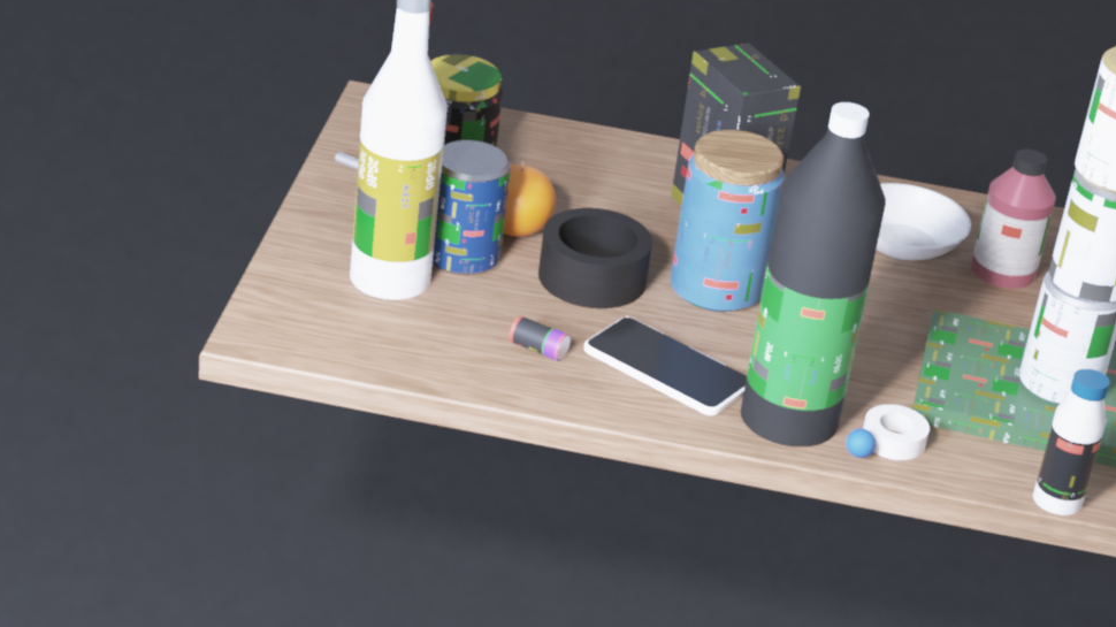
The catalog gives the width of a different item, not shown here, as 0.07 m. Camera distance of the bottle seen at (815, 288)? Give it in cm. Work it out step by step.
Physical size ≈ 8.6 cm
Opposite edges: (767, 264), (868, 284)
Size in the image = sqrt((868 - 767)^2 + (284 - 264)^2) = 103 px
Focal length ≈ 2440 px
Distance = focal length * physical size / size in the image = 2440 * 8.6 / 103 = 203.7 cm
